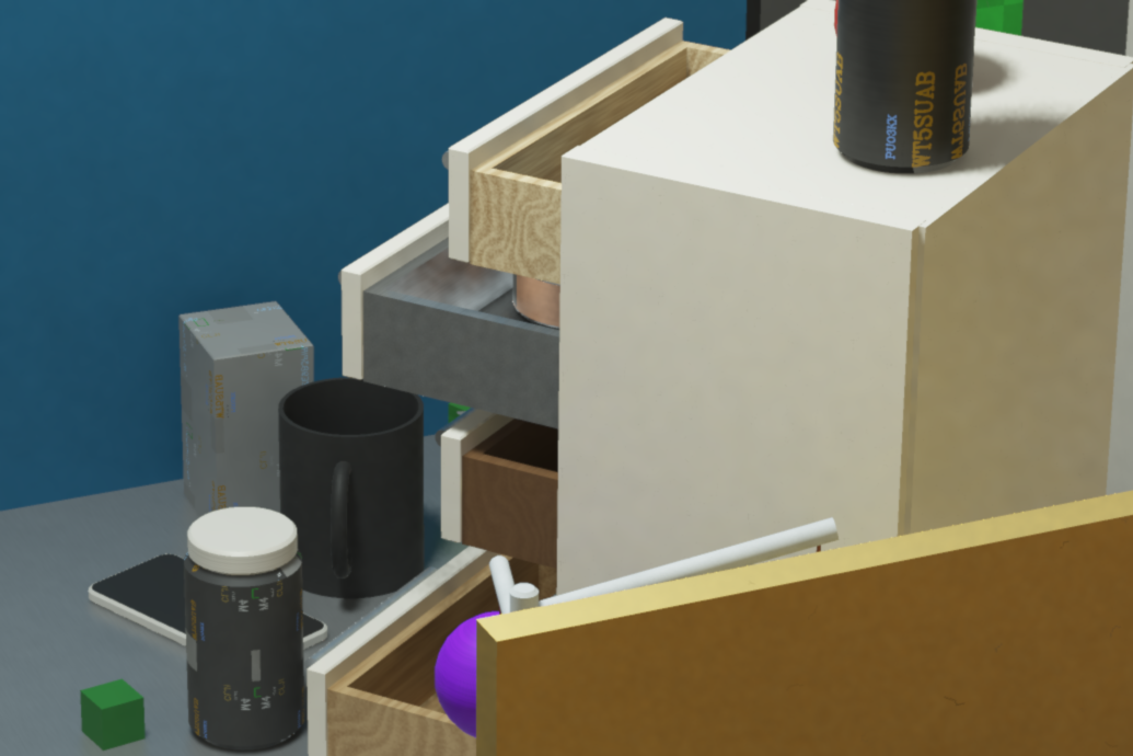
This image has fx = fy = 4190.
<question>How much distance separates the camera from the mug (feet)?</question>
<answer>Around 8.6 feet.</answer>
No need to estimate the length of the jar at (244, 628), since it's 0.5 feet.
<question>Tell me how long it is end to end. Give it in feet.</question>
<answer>0.5 feet.</answer>
